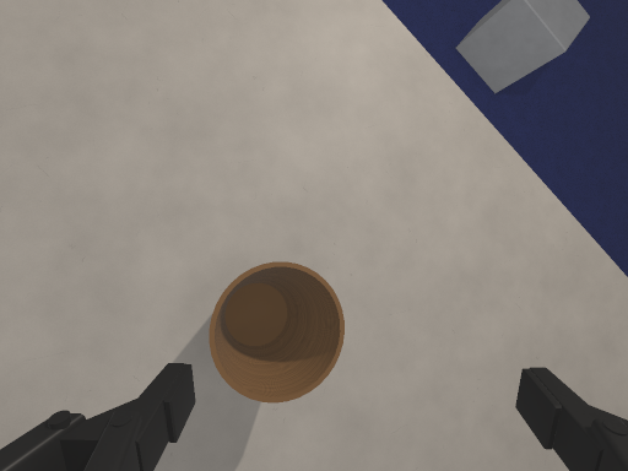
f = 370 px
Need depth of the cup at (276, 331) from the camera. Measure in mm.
297 millimetres
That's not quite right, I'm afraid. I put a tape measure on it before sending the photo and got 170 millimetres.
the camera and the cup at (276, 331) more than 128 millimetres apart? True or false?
true
